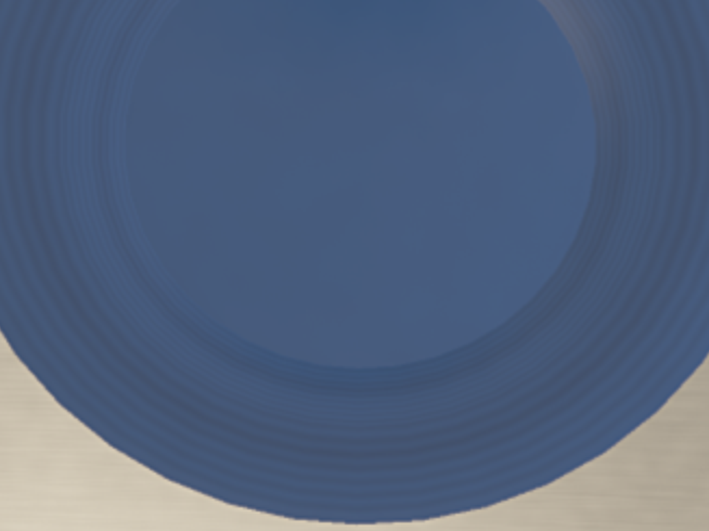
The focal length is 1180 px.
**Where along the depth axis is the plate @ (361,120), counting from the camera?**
0.322 m

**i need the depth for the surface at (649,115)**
0.315 m

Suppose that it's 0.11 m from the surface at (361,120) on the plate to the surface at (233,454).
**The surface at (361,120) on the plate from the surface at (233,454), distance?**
0.11 m

